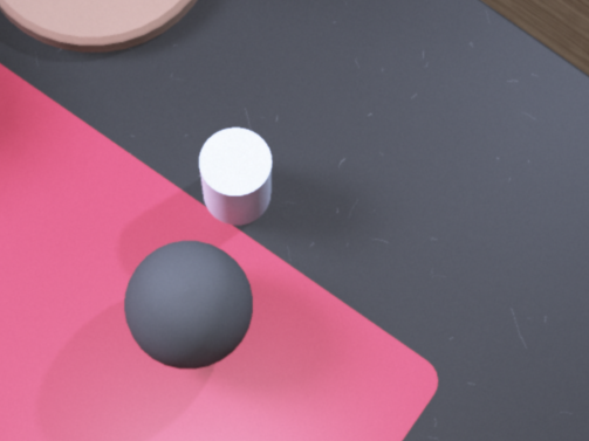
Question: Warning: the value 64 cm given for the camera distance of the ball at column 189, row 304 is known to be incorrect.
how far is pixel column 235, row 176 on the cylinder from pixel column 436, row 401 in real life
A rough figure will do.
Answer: Approx. 14 cm.

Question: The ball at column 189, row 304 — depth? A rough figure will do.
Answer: Approx. 53 cm.

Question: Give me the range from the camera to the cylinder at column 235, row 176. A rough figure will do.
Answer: Approx. 56 cm.

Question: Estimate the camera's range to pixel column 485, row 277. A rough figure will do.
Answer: Approx. 59 cm.

